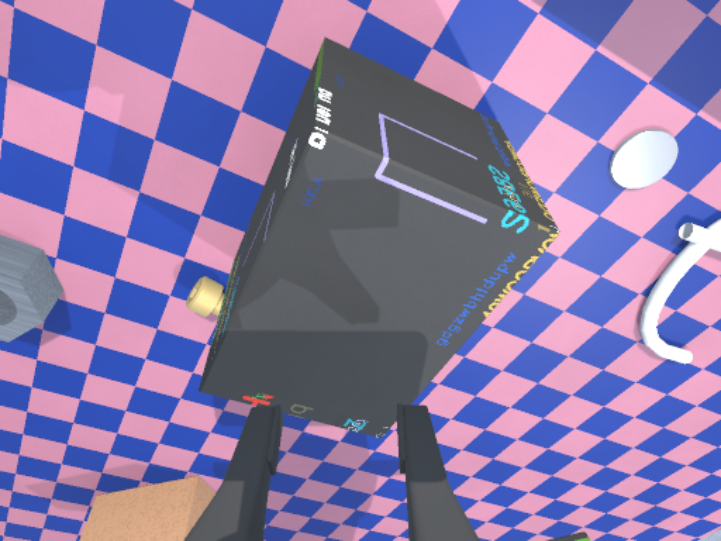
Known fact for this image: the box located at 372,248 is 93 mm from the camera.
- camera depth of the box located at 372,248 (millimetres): 93
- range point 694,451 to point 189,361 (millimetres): 222
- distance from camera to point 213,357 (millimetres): 111
